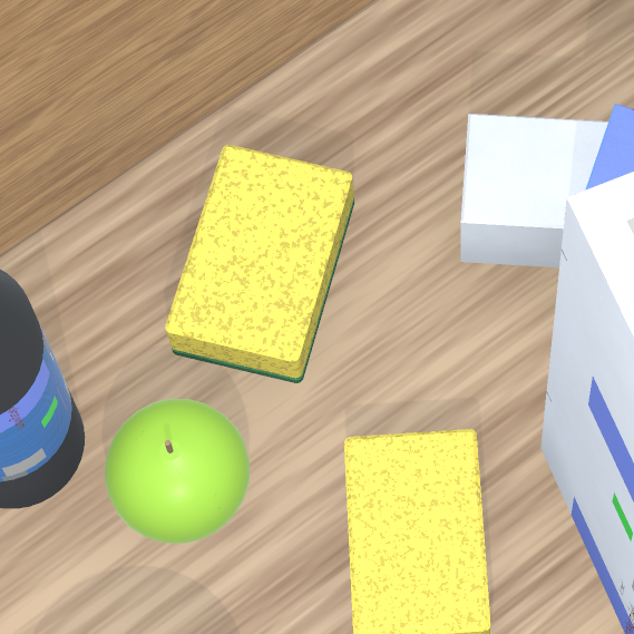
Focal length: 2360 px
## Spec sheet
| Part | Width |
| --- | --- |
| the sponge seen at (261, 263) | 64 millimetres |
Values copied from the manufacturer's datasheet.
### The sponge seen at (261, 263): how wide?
64 millimetres

